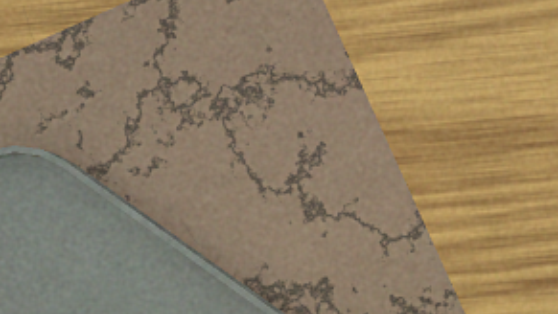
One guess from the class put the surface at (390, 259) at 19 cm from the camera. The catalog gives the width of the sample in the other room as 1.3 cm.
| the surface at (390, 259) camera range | 33.6 cm. |
